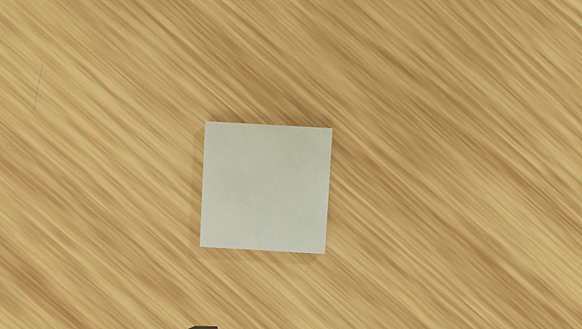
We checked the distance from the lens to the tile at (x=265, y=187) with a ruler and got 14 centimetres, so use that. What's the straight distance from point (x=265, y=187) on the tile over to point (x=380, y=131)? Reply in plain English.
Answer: It comes to 4.7 centimetres.
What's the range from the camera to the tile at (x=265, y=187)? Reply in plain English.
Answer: 14 centimetres.
